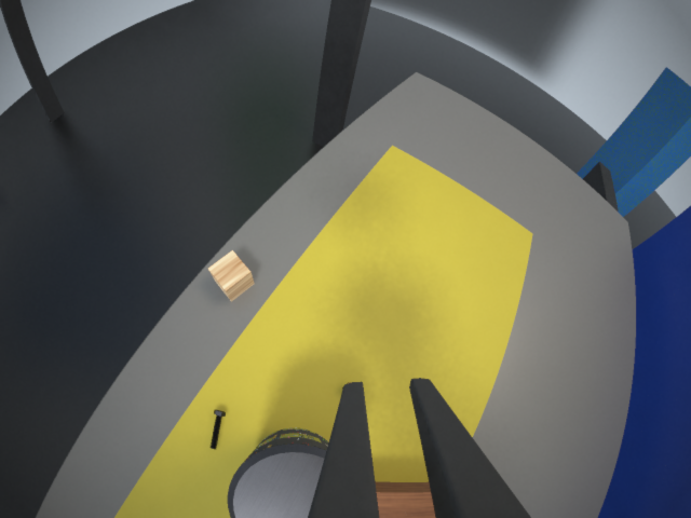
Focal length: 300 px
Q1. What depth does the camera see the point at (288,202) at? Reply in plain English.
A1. The depth of the point at (288,202) is 33.4 cm.

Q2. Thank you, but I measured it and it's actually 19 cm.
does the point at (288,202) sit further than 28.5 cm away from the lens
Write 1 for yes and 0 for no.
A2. 0

